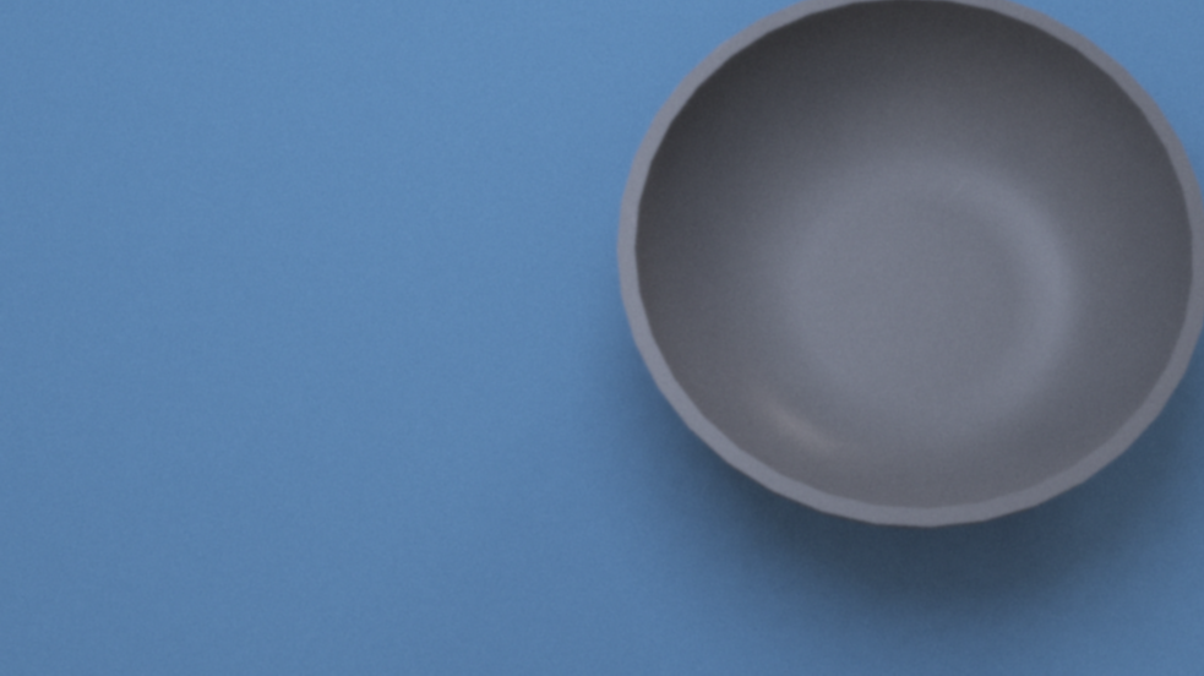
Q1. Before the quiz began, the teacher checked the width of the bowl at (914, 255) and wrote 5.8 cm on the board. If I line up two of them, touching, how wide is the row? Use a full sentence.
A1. That would be 11.6 cm.

